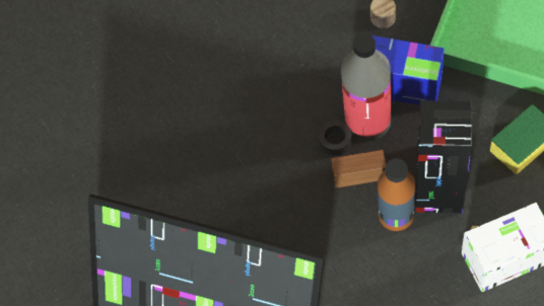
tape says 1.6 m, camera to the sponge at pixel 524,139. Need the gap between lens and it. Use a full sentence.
The camera sees the sponge at pixel 524,139 at a depth of 1.6 m.

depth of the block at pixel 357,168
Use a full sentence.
The z-distance from the camera to the block at pixel 357,168 is 1.58 m.

